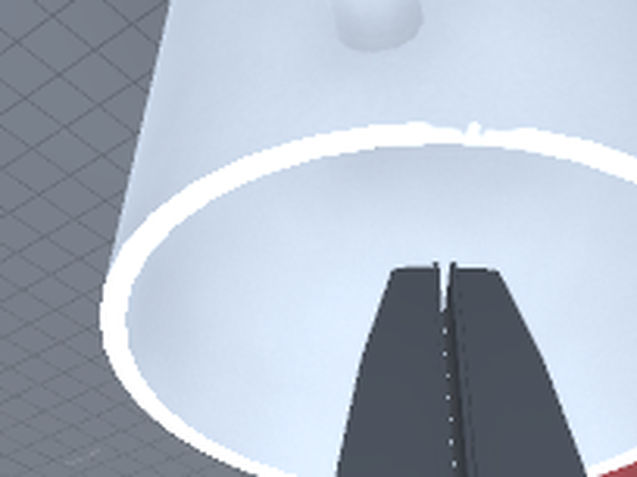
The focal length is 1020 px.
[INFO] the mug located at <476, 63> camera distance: 10.7 cm
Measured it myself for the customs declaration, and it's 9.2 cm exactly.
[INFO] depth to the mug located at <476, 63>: 9.2 cm
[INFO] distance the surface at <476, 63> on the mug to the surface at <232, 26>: 2.9 cm
